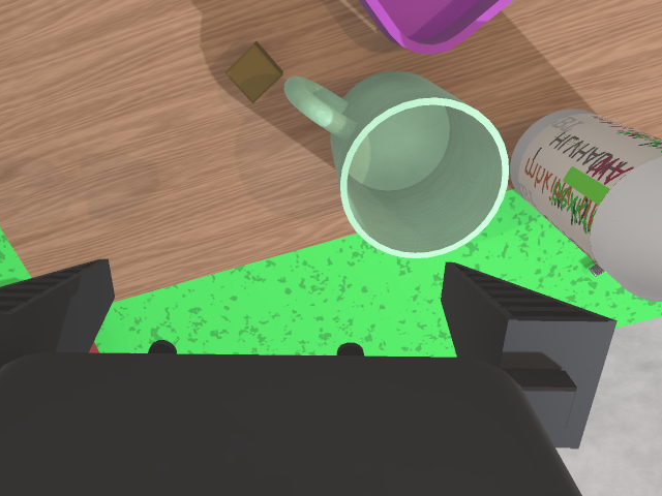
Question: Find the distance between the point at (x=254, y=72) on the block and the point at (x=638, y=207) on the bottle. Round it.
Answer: Around 20 cm.

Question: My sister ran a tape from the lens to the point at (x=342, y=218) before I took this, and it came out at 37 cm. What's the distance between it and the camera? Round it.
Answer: 37 cm.

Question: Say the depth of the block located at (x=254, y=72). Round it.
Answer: Around 30 cm.

